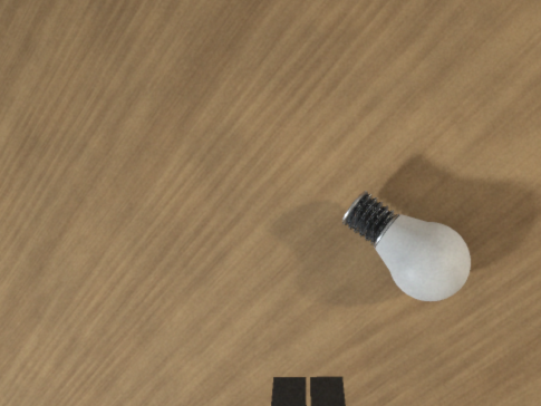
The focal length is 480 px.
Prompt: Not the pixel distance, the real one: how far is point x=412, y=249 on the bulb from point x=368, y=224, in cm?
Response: 3.2 cm.

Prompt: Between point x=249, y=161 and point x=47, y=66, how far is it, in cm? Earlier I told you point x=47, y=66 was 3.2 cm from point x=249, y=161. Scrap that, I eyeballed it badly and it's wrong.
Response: 21.2 cm.

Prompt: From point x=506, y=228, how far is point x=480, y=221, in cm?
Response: 1.5 cm.

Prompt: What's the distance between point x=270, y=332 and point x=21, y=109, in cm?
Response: 30.3 cm.

